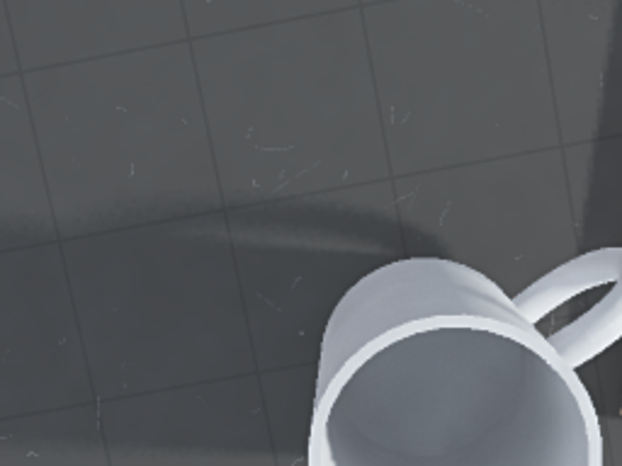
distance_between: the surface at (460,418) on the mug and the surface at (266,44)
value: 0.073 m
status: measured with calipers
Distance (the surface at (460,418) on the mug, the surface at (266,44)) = 0.073 m
